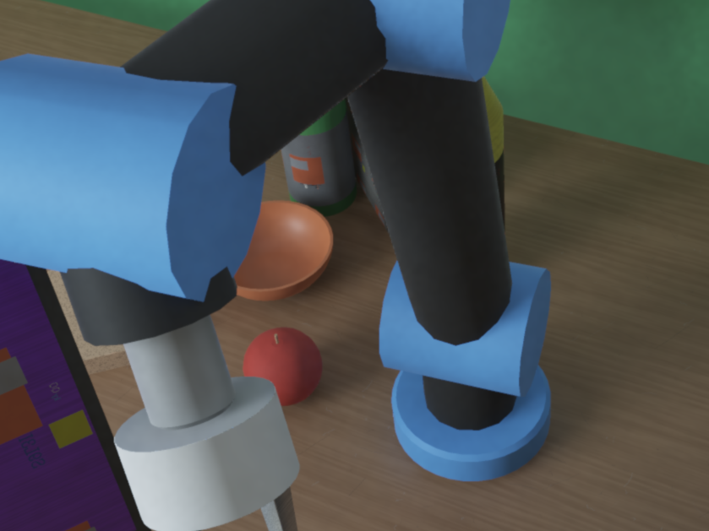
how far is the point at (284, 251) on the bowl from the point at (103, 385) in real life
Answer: My estimate is 21.9cm.
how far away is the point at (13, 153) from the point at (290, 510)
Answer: About 24.9cm apart.
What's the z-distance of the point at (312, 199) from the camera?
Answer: 120.1cm from the camera.
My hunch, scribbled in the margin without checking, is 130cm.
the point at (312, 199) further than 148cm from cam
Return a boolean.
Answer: false
